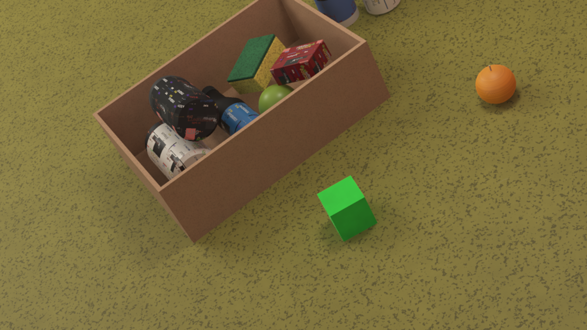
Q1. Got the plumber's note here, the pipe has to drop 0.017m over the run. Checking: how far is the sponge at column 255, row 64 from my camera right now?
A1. about 1.71m

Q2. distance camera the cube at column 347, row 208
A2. about 1.45m

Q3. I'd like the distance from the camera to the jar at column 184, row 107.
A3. about 1.59m

